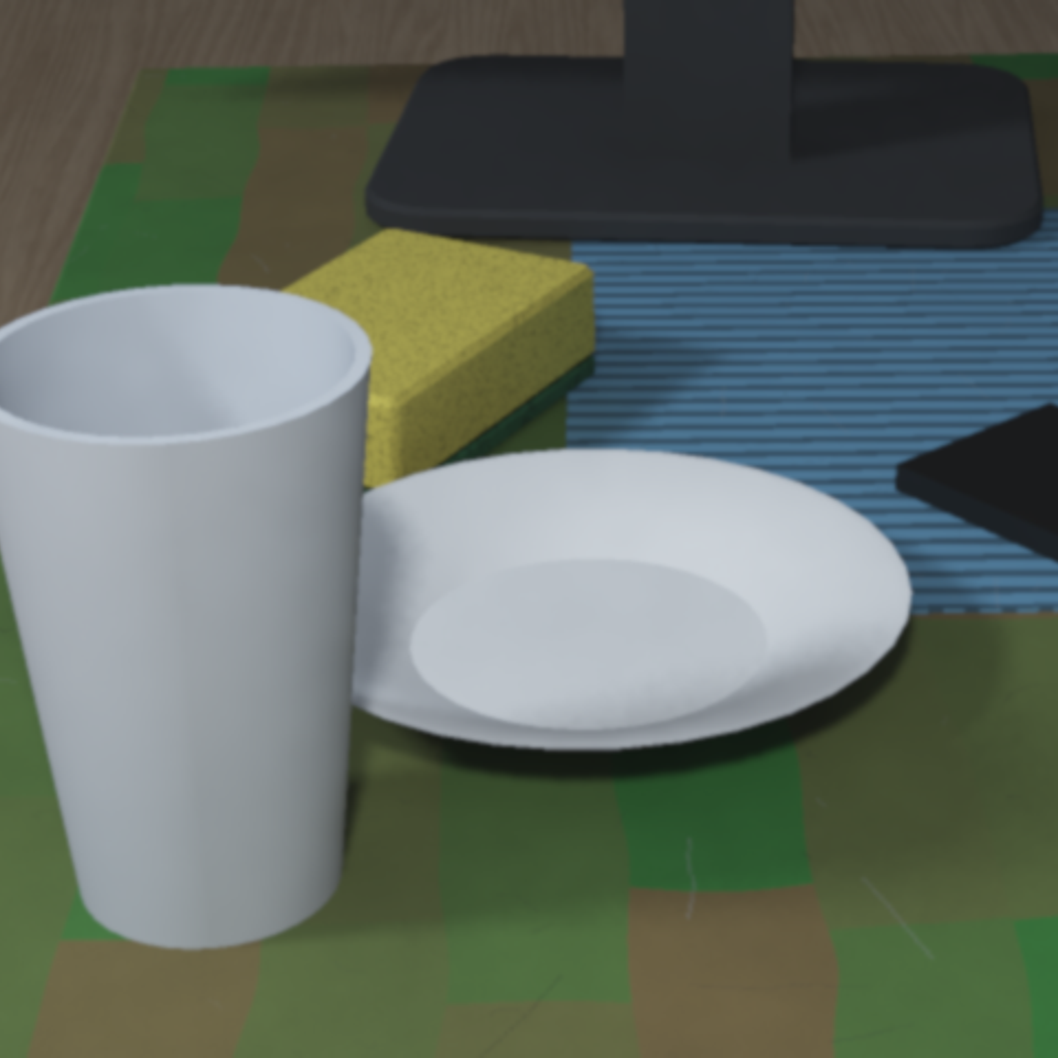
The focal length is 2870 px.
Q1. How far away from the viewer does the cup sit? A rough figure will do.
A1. about 21 inches

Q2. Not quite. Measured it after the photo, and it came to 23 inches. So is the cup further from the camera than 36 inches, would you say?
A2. no

